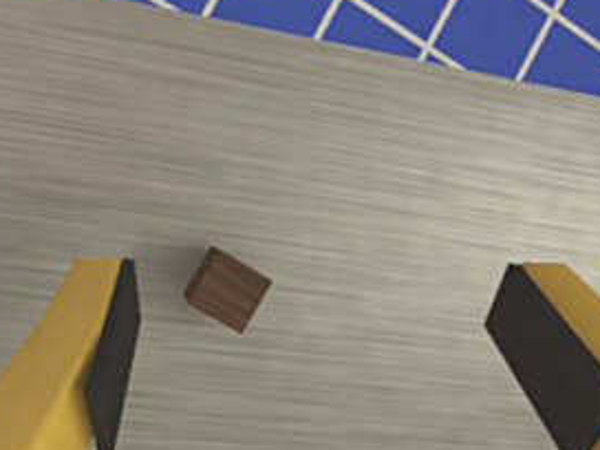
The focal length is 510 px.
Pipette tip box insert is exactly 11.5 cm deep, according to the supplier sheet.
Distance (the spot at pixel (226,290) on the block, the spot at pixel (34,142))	8.9 cm
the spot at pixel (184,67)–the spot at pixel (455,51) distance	11.3 cm
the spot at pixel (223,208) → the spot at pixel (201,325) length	4.7 cm
